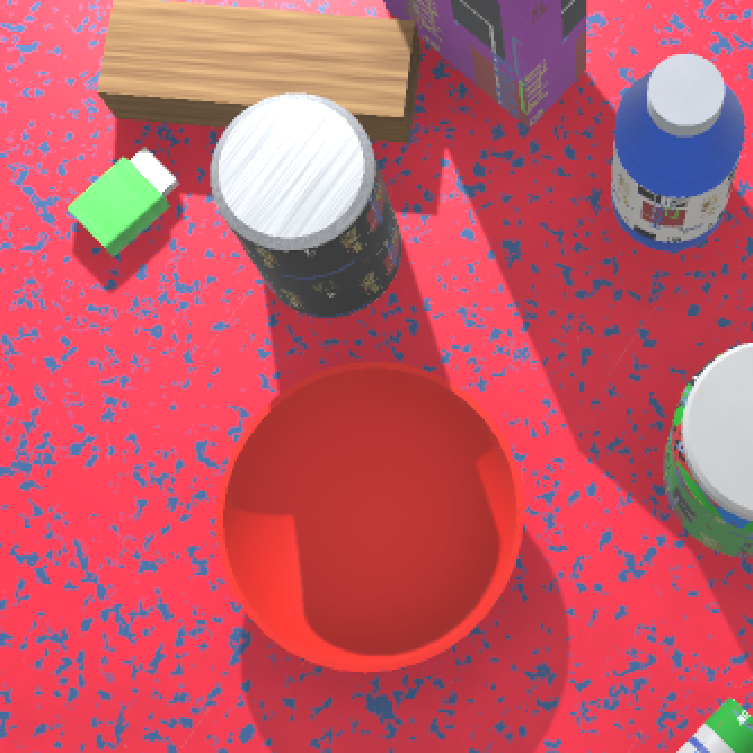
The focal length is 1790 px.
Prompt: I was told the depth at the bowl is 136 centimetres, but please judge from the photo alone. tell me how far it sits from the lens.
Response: The distance between the lens and the bowl is 78.5 centimetres.

